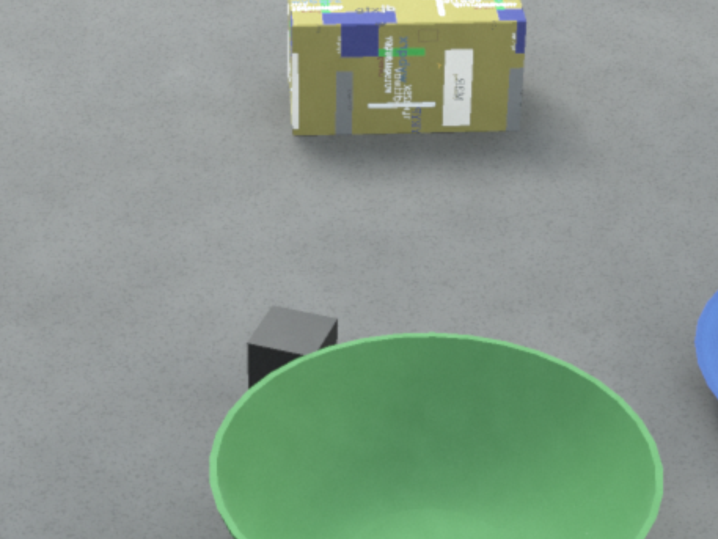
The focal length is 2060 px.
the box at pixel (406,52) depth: 1.152 m.
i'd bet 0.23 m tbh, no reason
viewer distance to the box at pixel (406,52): 1.152 m.
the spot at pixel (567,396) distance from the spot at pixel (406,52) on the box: 0.319 m.
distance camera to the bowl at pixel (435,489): 0.906 m.
